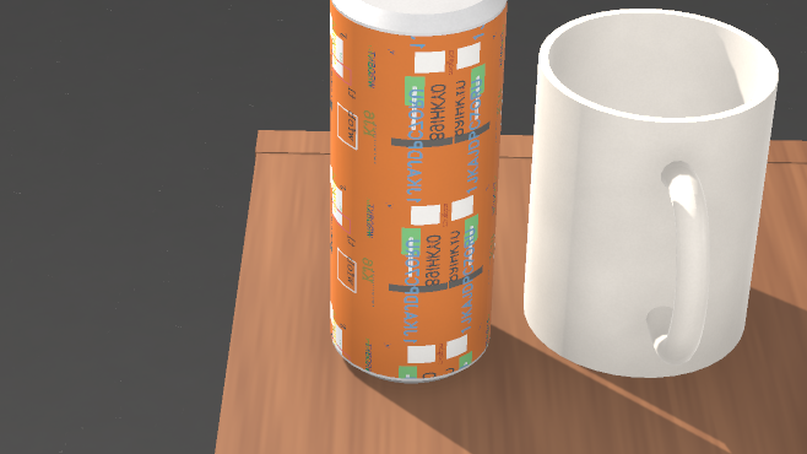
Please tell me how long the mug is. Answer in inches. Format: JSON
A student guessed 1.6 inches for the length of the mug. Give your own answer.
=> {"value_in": 4.8}
